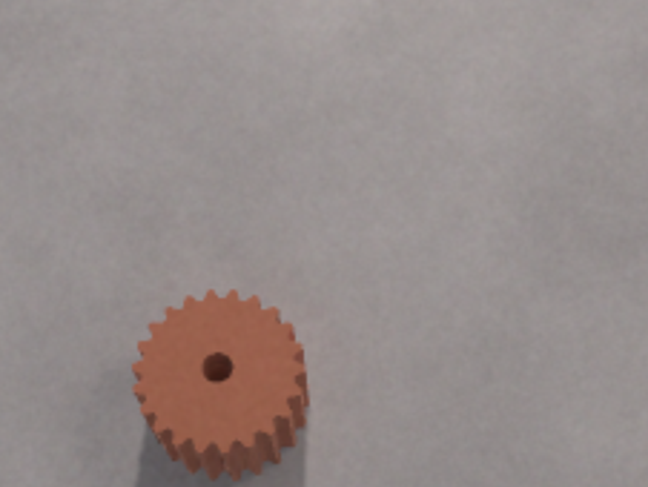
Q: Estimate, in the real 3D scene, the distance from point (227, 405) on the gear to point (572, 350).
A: ~83 millimetres
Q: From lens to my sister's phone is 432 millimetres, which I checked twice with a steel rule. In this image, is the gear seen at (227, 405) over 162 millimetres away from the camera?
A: Yes
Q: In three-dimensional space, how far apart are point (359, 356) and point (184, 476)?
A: ~50 millimetres
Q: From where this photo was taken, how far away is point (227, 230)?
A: ~246 millimetres
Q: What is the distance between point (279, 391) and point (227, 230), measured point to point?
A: ~59 millimetres
